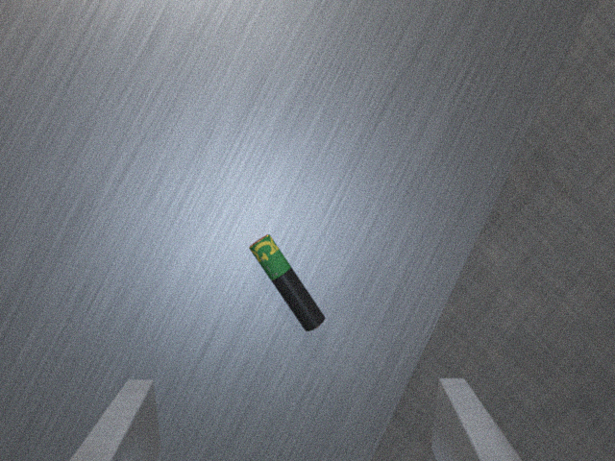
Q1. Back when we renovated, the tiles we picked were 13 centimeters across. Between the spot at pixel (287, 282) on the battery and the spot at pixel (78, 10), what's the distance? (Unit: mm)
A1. 138 mm

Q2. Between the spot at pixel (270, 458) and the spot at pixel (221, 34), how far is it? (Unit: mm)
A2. 185 mm

